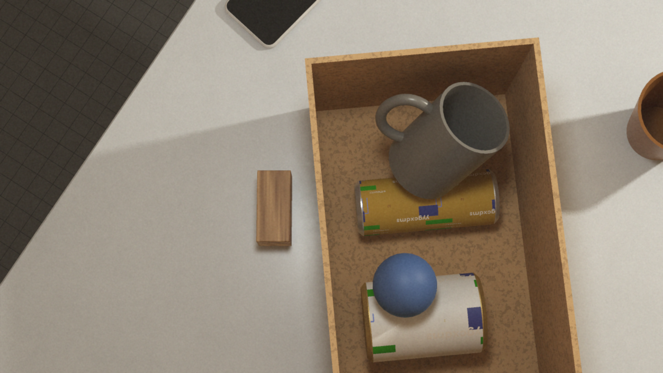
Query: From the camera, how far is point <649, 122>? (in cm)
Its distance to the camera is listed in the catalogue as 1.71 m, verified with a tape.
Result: 171 centimetres
